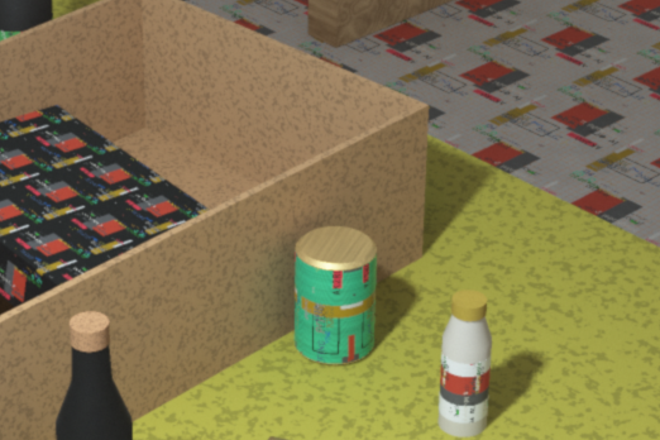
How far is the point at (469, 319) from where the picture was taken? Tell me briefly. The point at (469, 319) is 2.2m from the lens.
Depth: 2.2m.
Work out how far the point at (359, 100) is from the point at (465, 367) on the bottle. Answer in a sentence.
I get 0.43m.
